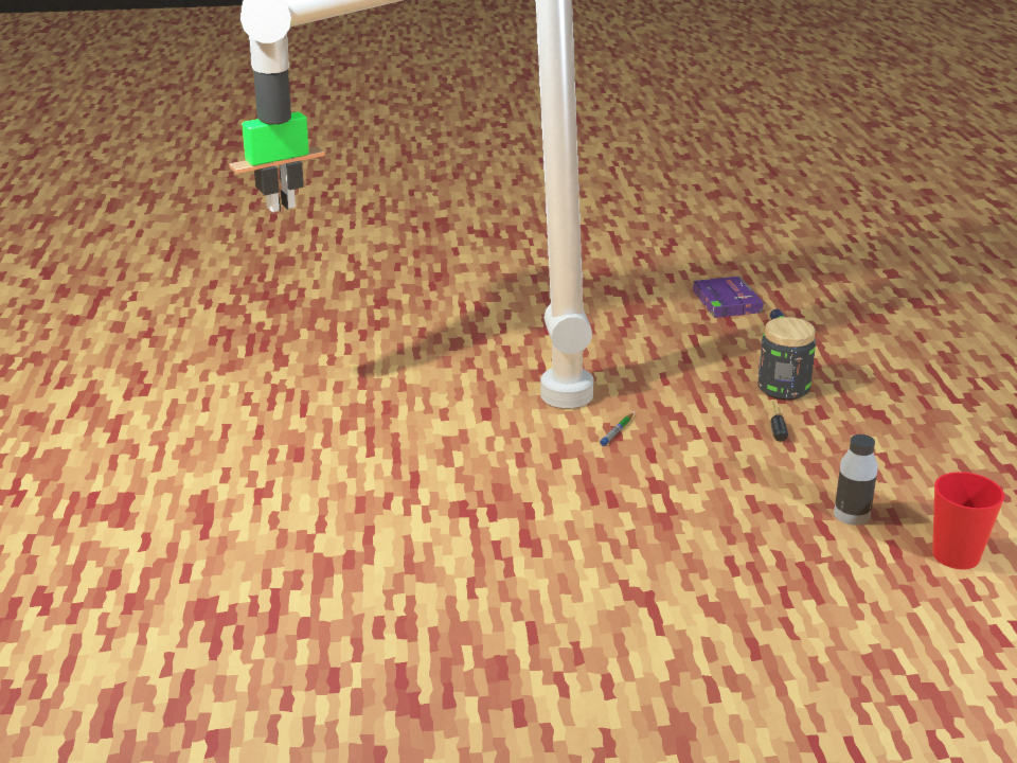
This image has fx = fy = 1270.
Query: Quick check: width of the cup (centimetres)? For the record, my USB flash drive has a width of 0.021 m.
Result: 7 cm.
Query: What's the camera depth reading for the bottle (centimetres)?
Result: 159 cm.
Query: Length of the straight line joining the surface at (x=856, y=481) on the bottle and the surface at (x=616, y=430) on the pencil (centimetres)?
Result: 36 cm.
